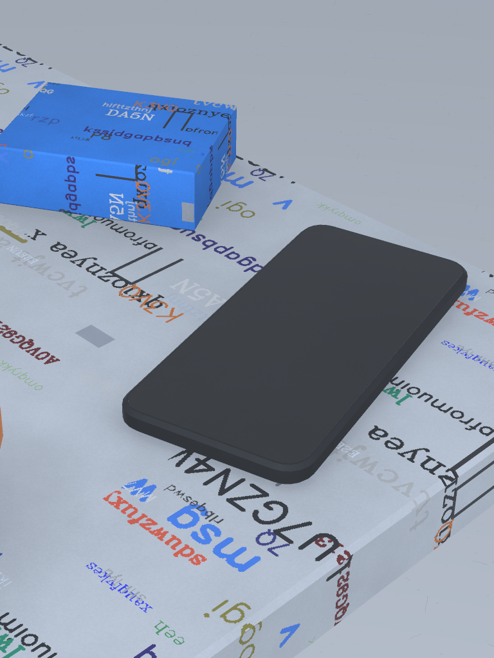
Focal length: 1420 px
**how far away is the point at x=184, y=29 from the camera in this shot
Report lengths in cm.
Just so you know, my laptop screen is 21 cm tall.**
275 cm

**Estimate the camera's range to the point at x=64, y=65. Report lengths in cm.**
259.7 cm

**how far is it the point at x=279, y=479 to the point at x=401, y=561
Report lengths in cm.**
4.8 cm

